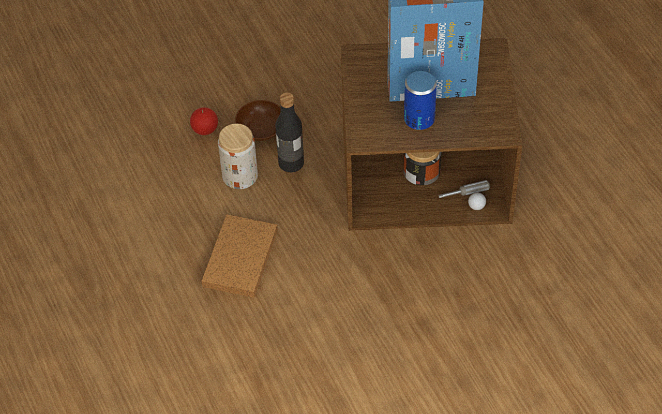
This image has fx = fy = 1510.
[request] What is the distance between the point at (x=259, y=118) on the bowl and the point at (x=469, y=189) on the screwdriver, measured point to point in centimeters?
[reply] 54cm.
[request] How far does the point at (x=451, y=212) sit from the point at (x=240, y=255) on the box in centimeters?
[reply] 49cm.
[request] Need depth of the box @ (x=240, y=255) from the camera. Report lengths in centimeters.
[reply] 333cm.
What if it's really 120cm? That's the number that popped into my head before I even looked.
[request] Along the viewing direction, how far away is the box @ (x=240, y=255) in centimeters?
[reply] 333cm.
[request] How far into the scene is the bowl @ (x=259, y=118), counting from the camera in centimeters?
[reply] 359cm.
